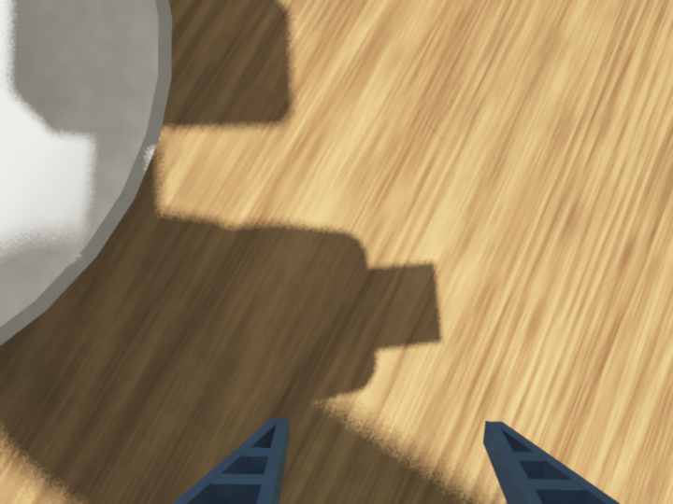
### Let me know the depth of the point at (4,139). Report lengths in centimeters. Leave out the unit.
12.9

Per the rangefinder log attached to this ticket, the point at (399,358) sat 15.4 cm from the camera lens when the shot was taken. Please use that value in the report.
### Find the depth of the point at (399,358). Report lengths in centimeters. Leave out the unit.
15.4

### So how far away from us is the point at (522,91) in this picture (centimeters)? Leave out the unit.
17.6

